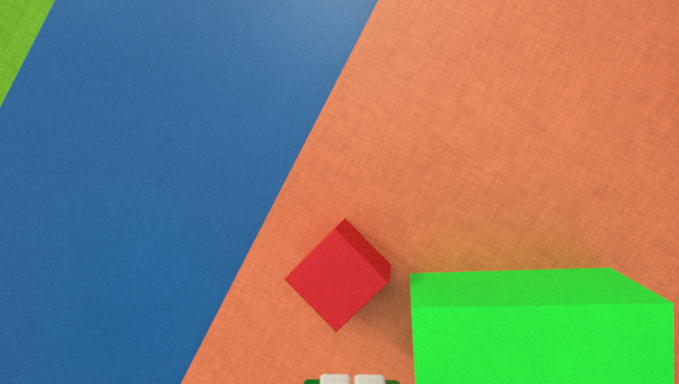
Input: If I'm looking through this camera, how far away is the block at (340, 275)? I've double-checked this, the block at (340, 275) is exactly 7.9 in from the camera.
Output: 7.9 in
